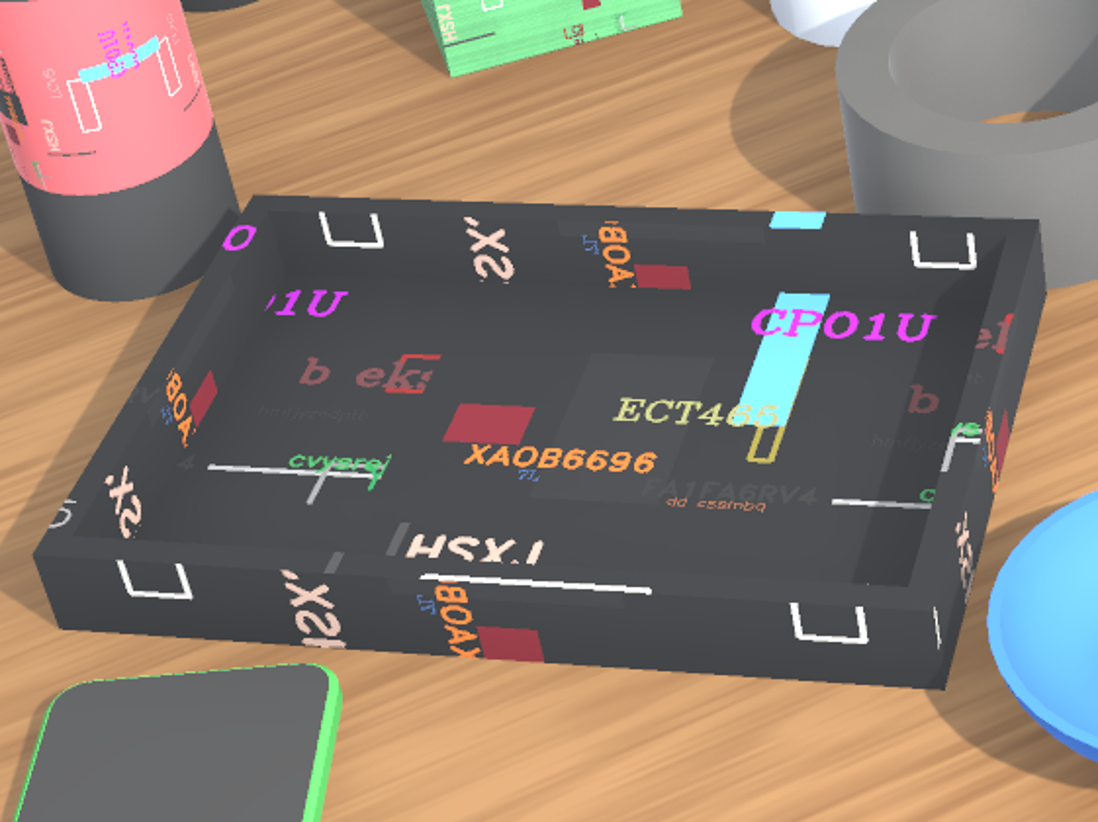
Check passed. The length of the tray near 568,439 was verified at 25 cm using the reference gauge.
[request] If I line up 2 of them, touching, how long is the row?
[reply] Going by the figure you gave, it's 50 cm.
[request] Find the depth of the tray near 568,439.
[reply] Depth: 86.8 cm.
